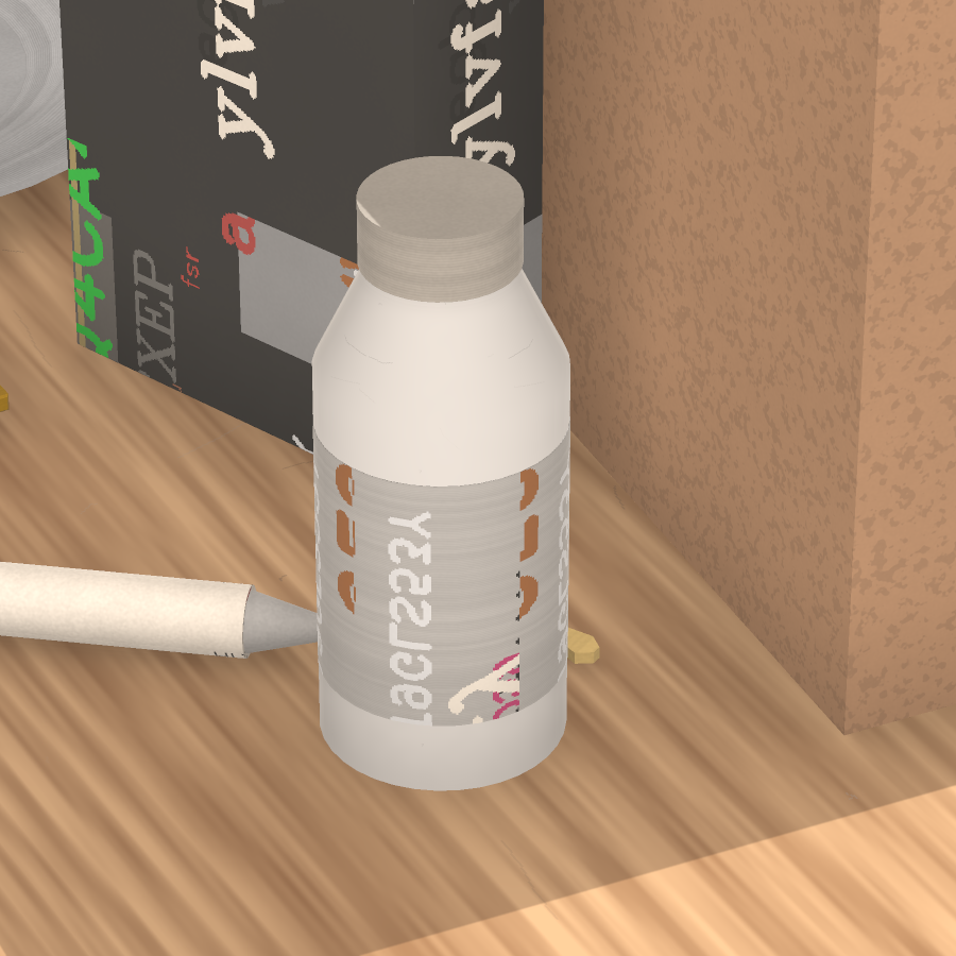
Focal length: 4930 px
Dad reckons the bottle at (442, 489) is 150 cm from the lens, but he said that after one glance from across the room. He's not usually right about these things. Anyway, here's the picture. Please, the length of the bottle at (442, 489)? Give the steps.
Depth ≈ 90.8 cm
Endpoints: (441, 156), (441, 789)
Span in the image = 789 - 156 = 633 px
Real span = depth * span in the image / focal length = 90.8 * 633 / 4930 = 11.7 cm
